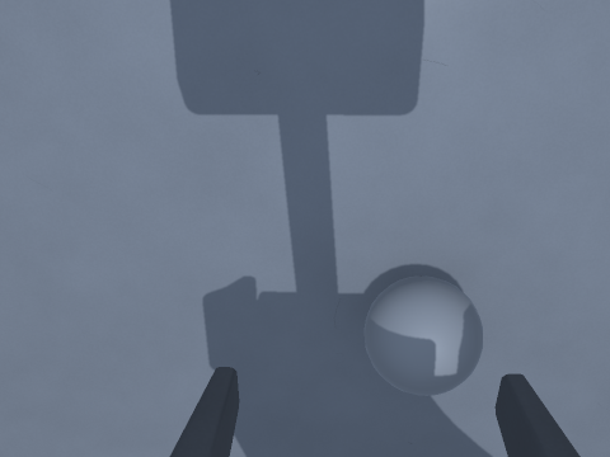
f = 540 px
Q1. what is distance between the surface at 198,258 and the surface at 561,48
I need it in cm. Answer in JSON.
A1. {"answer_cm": 13.7}

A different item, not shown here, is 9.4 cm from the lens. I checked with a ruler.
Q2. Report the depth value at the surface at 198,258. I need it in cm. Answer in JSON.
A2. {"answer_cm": 19.5}

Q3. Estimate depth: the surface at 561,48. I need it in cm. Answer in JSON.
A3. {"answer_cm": 15.7}

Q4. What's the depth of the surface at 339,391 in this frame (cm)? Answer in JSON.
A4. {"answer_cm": 22}

